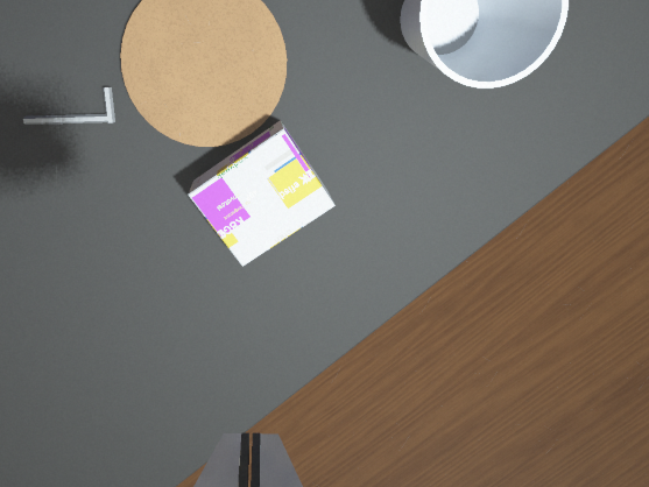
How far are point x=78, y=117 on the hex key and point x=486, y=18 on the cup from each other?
0.256 m or so.
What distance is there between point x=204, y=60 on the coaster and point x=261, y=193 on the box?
Looks like 0.09 m.
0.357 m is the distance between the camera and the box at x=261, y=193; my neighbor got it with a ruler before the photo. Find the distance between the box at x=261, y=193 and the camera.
It's 0.357 m away.
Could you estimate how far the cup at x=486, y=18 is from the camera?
0.364 m from the camera.
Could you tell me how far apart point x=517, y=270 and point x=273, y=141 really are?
0.964 m
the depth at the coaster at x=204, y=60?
That's 0.361 m.
